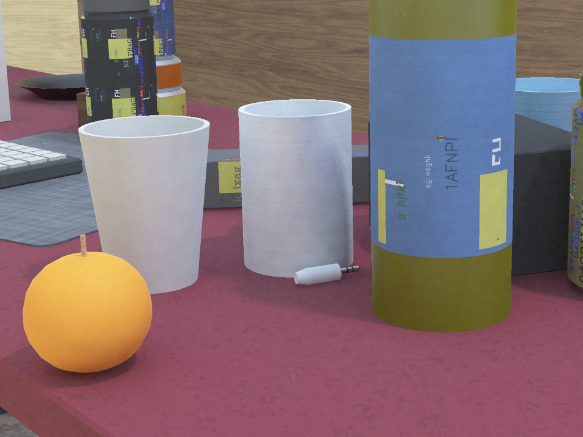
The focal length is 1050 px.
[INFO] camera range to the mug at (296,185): 61.7 centimeters
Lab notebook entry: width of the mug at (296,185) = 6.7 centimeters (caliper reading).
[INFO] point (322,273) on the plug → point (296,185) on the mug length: 5.4 centimeters
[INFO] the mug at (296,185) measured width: 6.7 centimeters
